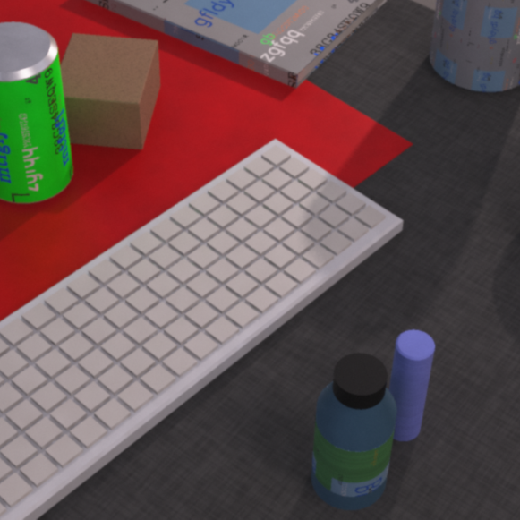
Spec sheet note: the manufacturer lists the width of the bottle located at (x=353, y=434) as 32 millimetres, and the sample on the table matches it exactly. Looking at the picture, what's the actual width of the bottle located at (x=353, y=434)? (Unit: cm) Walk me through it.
Actual size = 3.2 cm (given)
So the width is 3.2 cm.
